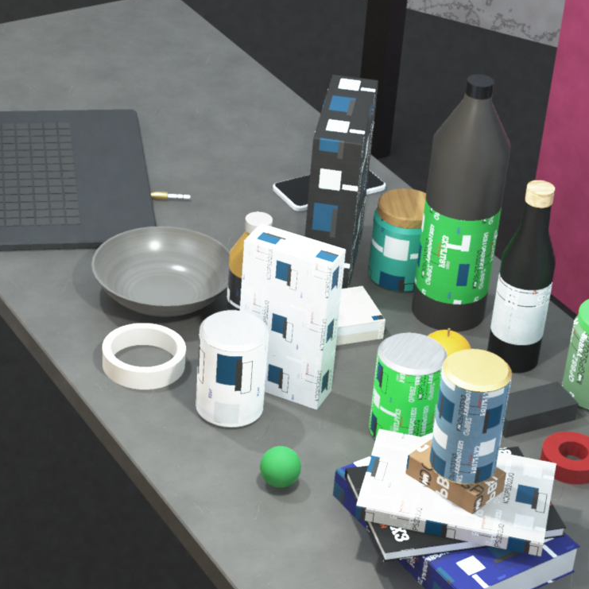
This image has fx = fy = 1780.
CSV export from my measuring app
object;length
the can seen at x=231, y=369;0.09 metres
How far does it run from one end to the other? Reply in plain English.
The overall length of the can seen at x=231, y=369 works out to 0.09 metres.
